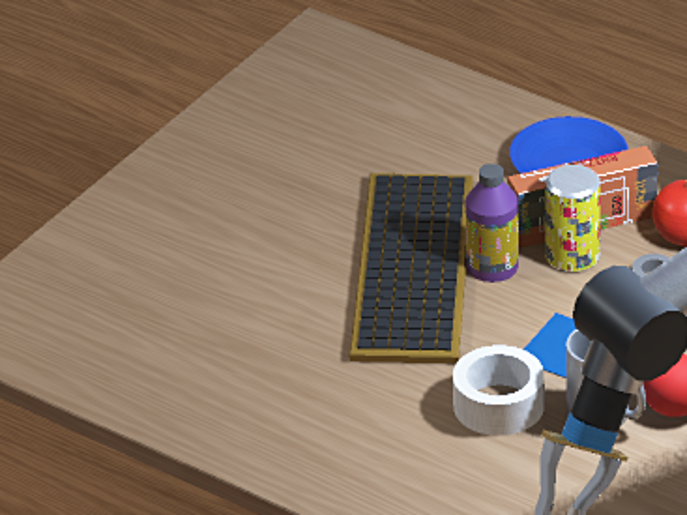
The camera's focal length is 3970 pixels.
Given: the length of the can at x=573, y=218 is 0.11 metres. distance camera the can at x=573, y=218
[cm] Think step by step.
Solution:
Actual size = 11.0 cm (from the question)
Edge pixels: (573, 165), (573, 270)
Size in pixels = 270 - 165 = 105 px
Distance = focal length * actual size / size in pixels = 3970 * 11.0 / 105 = 415.9 cm
